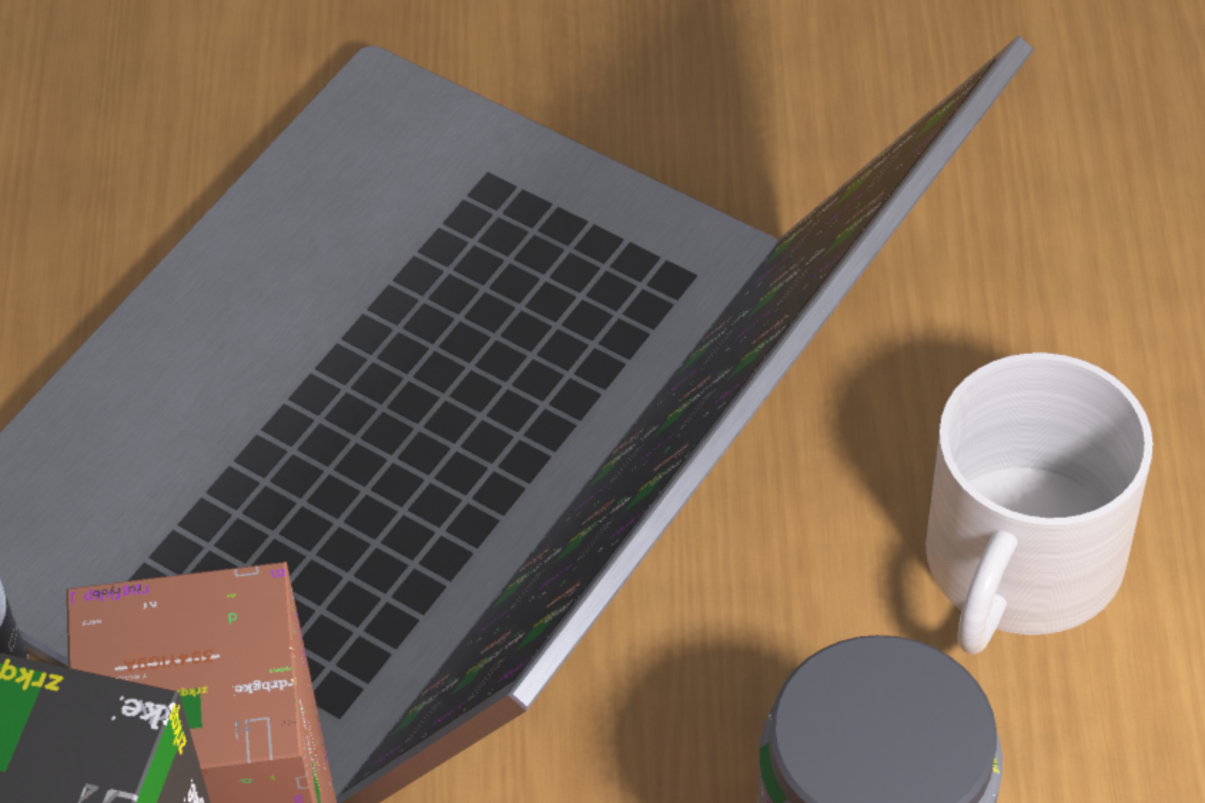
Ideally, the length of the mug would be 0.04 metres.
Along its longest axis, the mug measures 0.11 metres.
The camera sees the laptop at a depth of 1.22 metres.
